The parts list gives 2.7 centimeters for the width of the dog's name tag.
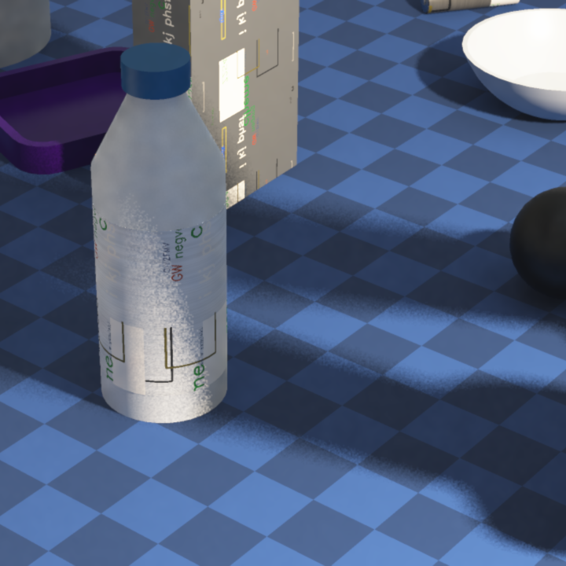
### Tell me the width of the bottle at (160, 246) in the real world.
About 5.9 centimeters.

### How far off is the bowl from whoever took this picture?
About 120.4 centimeters.

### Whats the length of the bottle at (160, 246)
About 17.7 centimeters.

